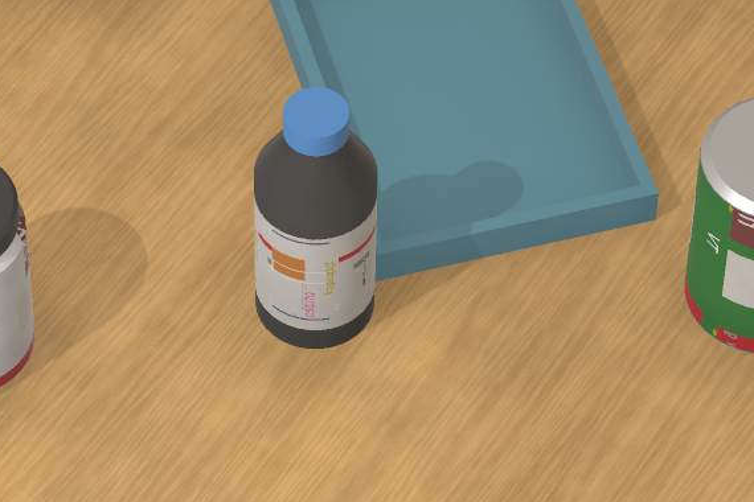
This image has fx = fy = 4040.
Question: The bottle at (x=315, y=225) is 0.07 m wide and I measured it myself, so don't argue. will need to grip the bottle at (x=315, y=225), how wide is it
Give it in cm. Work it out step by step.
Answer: Physical span ~ 7.0 cm (your figure)
So the width is 7.0 cm.
